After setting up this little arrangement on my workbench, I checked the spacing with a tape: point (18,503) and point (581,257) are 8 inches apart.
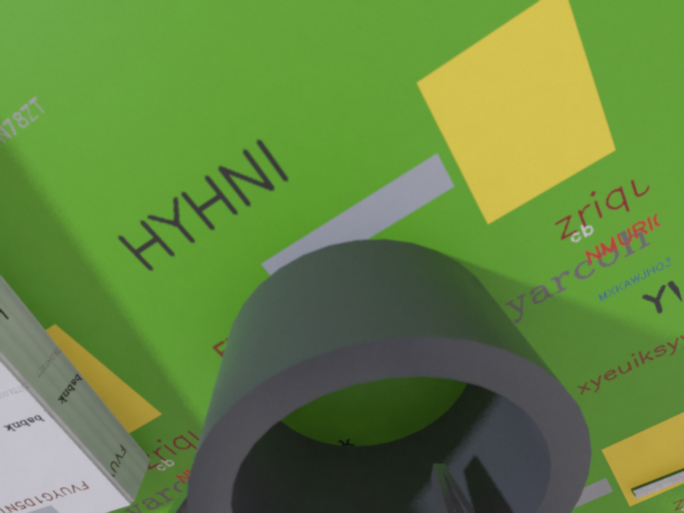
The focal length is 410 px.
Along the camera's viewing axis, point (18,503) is 5 inches out.
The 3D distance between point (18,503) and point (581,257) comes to 8 inches.
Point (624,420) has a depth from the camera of 7 inches.
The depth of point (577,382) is 6 inches.
